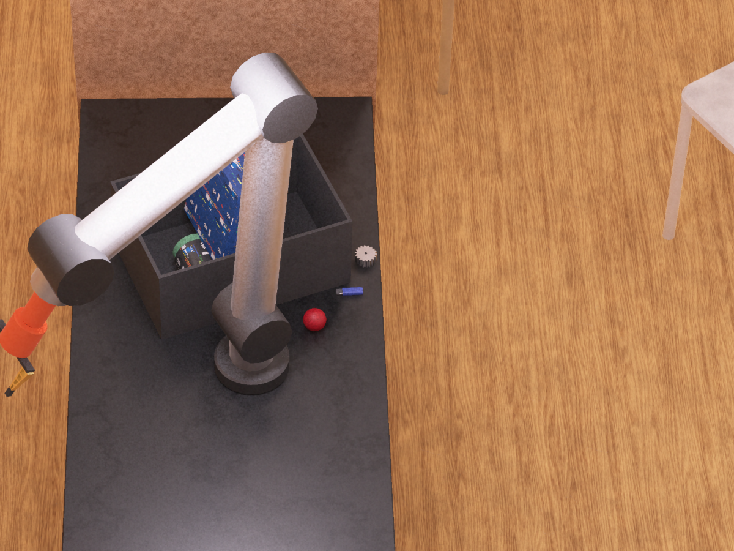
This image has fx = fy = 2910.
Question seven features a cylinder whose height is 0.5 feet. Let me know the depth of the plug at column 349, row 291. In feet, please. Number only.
17.9

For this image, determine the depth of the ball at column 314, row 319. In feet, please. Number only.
17.7

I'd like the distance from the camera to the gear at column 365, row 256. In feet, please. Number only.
18.1

